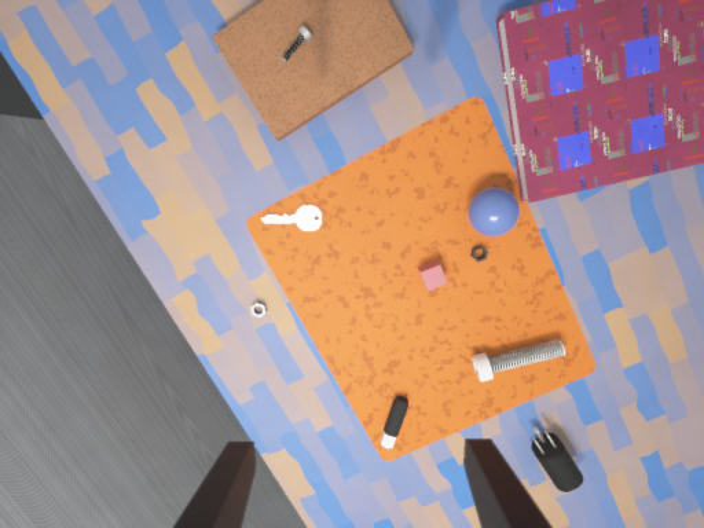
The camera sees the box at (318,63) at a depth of 331 mm.
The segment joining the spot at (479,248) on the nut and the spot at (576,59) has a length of 164 mm.
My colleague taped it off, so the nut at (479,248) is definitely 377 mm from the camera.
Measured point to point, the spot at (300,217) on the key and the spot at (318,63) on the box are 126 mm apart.
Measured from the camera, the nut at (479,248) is 377 mm away.
